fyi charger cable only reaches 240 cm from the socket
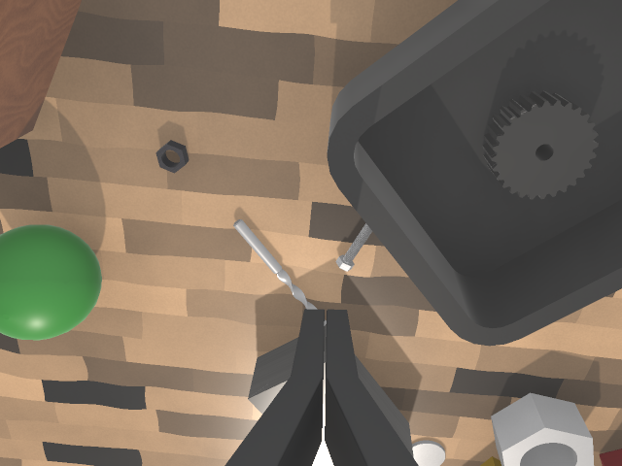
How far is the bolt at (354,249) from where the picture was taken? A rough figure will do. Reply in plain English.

About 20 cm from the camera.

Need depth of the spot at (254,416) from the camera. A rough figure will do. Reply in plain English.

Its depth is about 25 cm.

